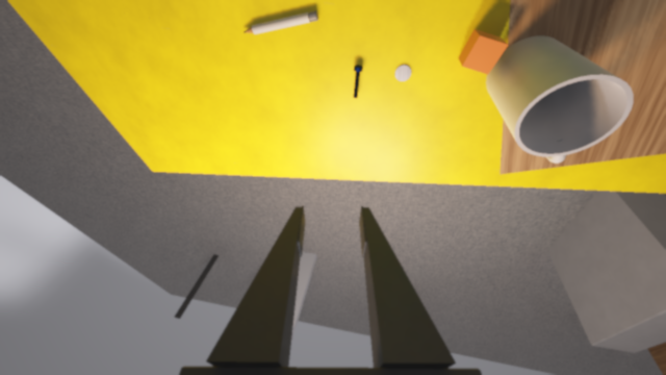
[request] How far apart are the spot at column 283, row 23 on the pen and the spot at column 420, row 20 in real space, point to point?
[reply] 151 millimeters.
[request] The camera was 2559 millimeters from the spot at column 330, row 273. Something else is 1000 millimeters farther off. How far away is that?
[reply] 3559 millimeters.
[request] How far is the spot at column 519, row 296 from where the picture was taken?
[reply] 2058 millimeters.
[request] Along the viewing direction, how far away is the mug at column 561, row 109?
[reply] 234 millimeters.
